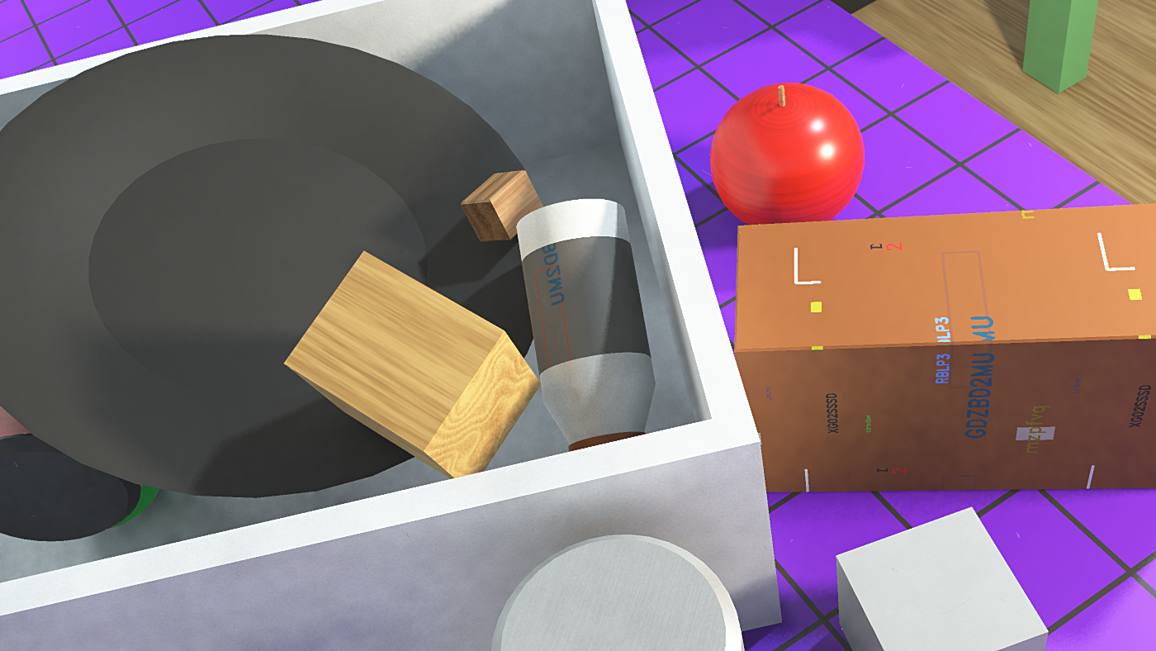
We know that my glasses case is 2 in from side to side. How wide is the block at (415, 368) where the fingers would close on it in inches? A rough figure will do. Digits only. 2
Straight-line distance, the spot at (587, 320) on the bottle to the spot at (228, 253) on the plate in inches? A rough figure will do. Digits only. 6
